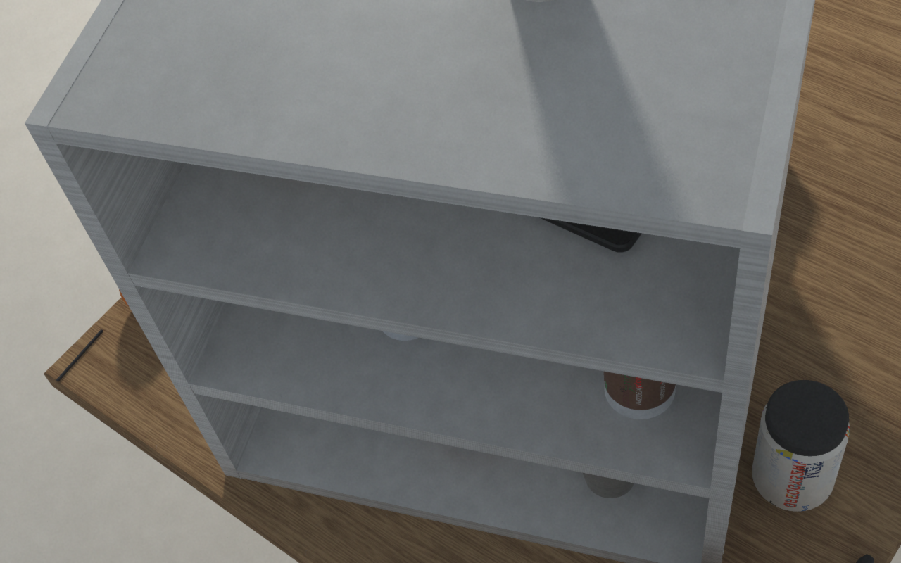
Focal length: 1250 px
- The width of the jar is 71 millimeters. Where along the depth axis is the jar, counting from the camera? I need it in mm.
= 1035
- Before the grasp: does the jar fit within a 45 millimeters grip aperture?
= No
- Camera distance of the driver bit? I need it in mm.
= 1315
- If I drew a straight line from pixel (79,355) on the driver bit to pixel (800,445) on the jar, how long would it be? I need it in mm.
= 738
